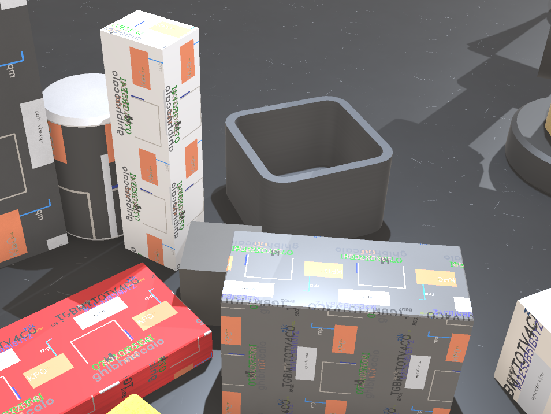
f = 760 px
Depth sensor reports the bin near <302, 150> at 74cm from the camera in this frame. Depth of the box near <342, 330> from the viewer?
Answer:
46cm
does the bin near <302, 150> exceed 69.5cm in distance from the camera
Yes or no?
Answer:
Yes
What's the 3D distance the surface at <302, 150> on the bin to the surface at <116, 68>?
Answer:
24.6cm
